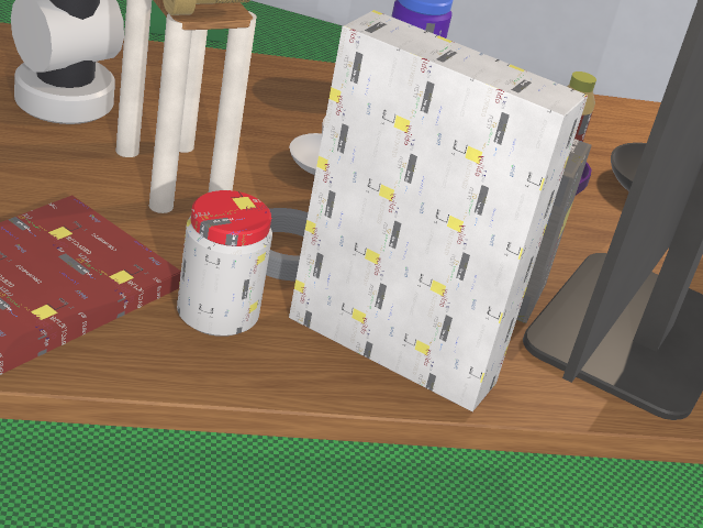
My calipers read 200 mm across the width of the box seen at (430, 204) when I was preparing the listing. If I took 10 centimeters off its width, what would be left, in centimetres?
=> 10
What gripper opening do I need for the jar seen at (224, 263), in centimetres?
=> 7.4
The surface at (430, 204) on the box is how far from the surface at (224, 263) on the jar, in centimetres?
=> 18.5
